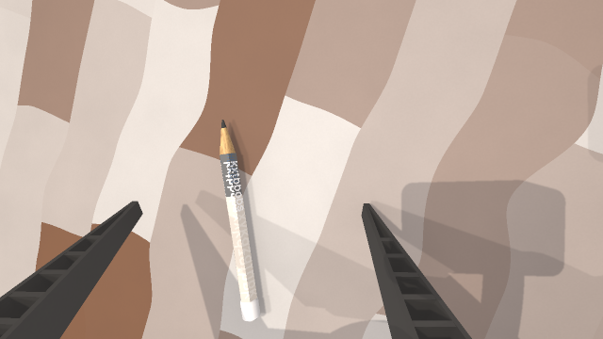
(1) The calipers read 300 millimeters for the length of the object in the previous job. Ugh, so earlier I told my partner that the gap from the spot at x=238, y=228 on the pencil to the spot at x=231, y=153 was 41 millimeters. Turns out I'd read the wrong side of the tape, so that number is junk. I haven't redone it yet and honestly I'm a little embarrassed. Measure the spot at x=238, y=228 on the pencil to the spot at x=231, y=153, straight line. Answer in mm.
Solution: 37 millimeters.
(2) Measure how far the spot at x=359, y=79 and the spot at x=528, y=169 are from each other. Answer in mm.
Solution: 82 millimeters.
